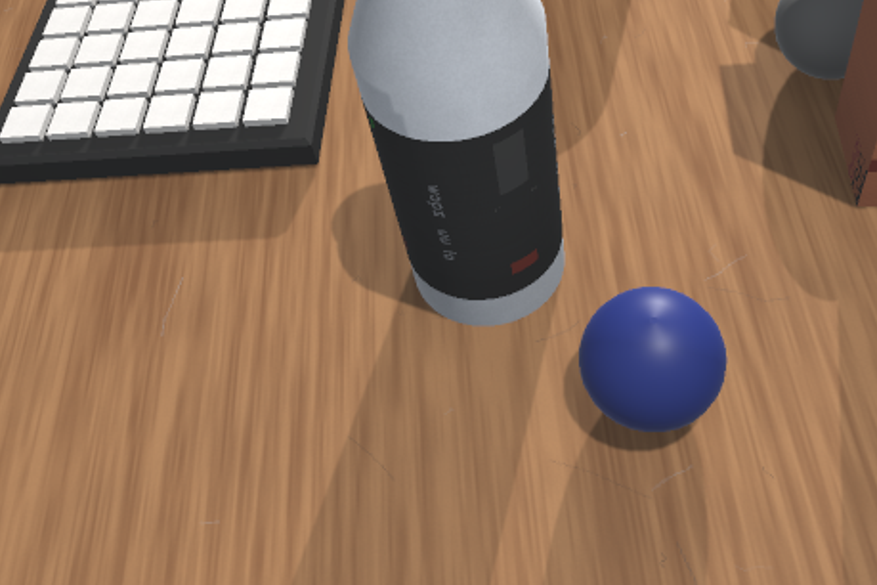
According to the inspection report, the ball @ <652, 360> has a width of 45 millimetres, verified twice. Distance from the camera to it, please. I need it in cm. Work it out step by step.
Real size ≈ 4.5 cm, as given
Endpoints: (579, 359), (725, 359)
Apparent size = 725 - 579 = 146 px
Focal length ≈ 980 px
Distance = focal length × real size / apparent size = 980 × 4.5 / 146 = 30.2 cm
